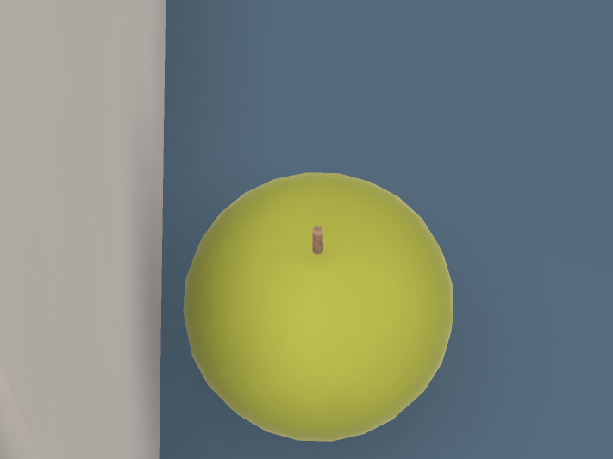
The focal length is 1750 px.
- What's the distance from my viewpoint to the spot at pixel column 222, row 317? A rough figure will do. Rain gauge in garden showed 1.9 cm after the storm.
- About 42 cm
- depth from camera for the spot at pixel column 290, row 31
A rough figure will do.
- About 52 cm
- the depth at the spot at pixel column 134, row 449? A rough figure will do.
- About 40 cm
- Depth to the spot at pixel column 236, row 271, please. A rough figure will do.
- About 42 cm
